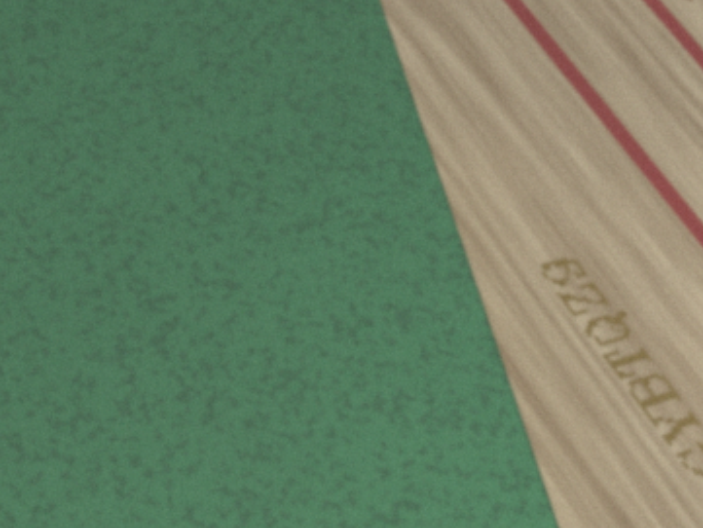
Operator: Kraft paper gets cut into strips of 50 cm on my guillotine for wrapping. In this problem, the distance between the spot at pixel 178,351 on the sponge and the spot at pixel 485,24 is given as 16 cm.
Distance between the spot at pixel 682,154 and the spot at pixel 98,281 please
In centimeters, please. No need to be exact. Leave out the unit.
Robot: 16
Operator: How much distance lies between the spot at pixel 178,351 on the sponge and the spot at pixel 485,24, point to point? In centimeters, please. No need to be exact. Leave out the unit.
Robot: 16
